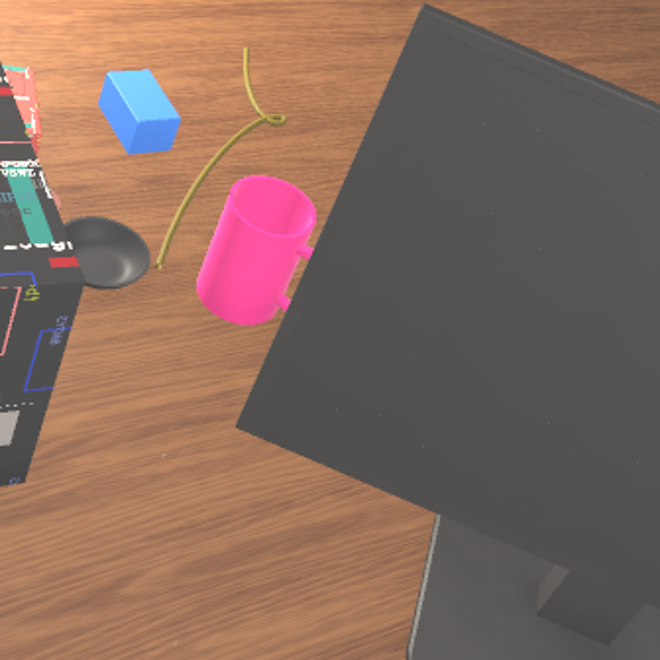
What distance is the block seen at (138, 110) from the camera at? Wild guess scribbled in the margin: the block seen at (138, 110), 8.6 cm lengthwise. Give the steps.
Real size ≈ 8.1 cm
Endpoints: (116, 72), (162, 150)
Apparent size = √((162 − 116)² + (150 − 72)²) = 91 px
Focal length ≈ 1290 px
Distance = focal length × real size ÷ apparent size = 1290 × 8.1 ÷ 91 = 114.8 cm
